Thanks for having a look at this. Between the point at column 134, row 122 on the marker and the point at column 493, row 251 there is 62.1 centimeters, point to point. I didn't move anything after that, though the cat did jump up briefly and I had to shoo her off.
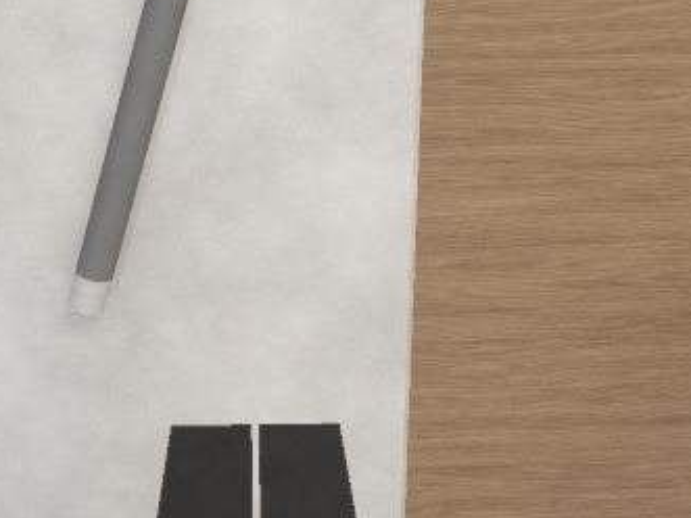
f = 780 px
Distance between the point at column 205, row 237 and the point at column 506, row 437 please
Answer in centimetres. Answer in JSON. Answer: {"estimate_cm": 70.5}
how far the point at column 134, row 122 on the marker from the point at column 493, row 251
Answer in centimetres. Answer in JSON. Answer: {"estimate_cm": 62.1}
